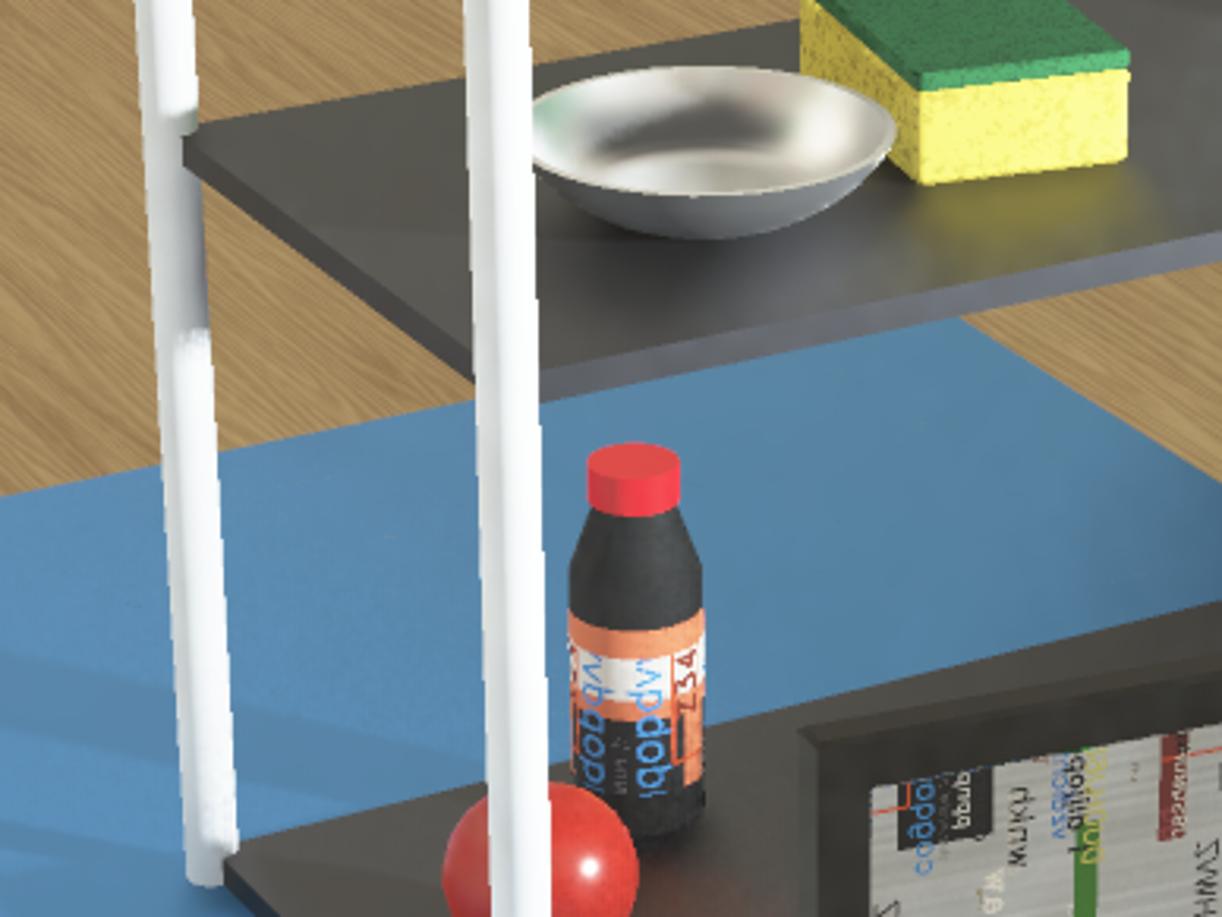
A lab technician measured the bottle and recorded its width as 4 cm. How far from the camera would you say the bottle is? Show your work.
Actual span = 4.0 cm (as stated)
Opposite edges: (572, 641), (701, 638)
Apparent span = sqrt((701 - 572)**2 + (641 - 638)**2) = 129 px
Focal length ~ 5200 px
Depth = focal length * actual span / apparent span = 5200 * 4.0 / 129 = 161.2 cm
